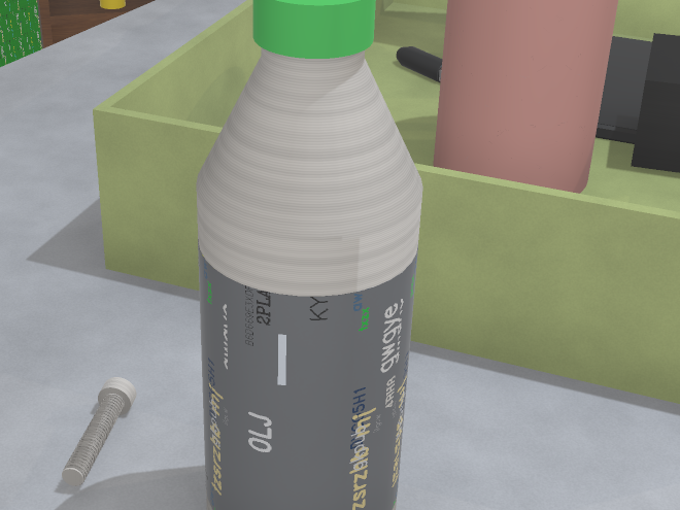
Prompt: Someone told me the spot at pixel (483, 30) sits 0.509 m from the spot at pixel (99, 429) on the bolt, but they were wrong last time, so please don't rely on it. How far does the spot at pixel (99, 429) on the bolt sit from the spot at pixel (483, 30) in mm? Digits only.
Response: 254

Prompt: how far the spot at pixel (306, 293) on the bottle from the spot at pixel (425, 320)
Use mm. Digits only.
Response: 167

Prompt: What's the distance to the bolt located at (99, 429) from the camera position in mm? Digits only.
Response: 386

